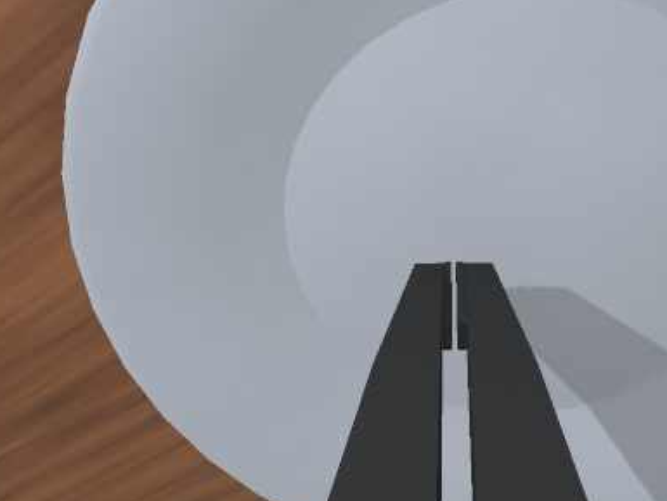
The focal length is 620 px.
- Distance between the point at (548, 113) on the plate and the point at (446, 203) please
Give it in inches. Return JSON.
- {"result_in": 1.4}
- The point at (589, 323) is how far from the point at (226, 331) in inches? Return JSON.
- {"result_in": 4.2}
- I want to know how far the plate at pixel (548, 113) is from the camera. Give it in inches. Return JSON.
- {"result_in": 5.8}
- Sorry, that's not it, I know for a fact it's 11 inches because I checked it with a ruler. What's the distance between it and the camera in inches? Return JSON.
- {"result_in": 11}
